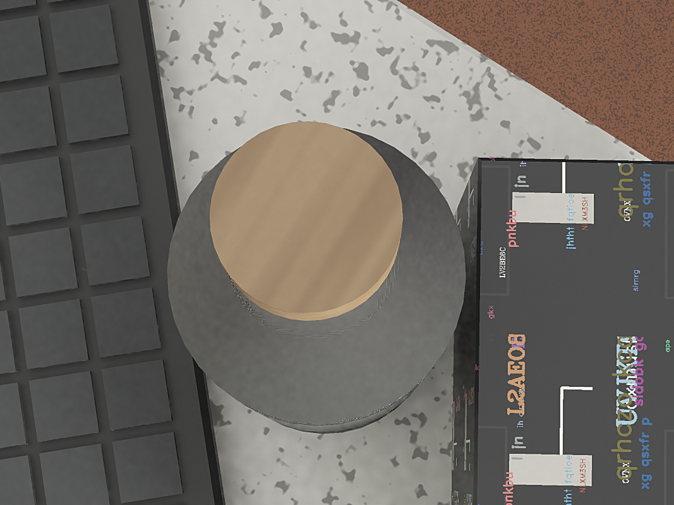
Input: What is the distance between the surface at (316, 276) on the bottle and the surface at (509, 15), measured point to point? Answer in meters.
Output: 0.993
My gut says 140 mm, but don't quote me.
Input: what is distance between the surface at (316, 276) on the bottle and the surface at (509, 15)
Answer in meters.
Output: 0.993
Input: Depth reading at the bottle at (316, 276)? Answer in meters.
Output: 0.314
